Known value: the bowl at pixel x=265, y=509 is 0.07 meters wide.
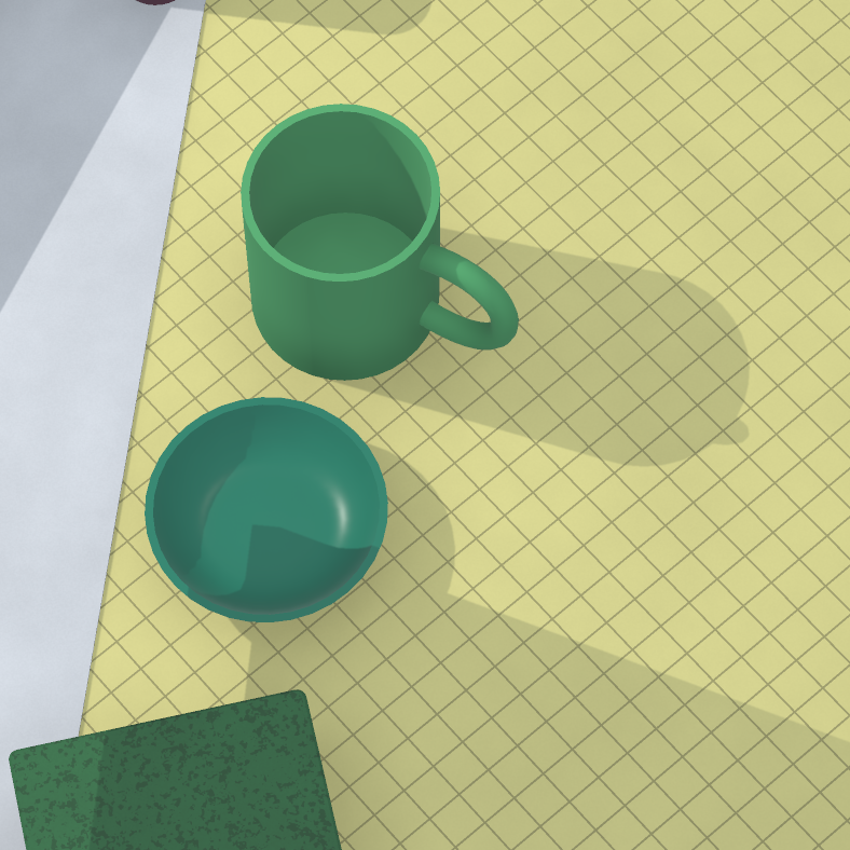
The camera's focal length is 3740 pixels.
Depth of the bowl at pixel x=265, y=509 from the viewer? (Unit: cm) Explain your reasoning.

Physical size ≈ 7.0 cm (given)
Opposite edges: (145, 509), (387, 509)
Size in pixels = 387 - 145 = 242 px
Depth = focal length × physical size / size in pixels = 3740 × 7.0 / 242 = 108.2 cm
